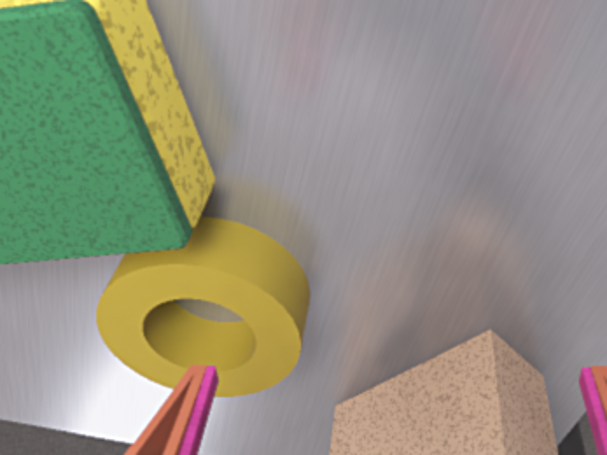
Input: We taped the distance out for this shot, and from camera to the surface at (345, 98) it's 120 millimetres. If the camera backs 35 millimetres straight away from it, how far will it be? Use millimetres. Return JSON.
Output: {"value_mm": 155}
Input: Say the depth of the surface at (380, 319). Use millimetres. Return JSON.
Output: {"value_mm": 161}
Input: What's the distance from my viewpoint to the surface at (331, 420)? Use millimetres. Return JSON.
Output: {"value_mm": 194}
